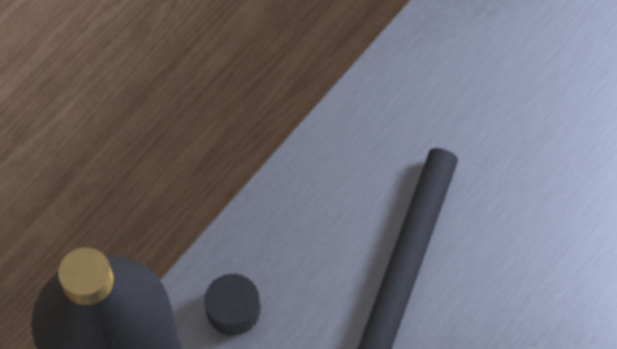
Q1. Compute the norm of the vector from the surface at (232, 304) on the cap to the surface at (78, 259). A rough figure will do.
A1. Just about 31 cm.

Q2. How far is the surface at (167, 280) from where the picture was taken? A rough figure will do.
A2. That's 135 cm.

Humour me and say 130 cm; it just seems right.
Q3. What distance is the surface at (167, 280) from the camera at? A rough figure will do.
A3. 135 cm or so.

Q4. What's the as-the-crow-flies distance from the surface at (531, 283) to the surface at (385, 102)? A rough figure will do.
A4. That's roughly 20 cm.

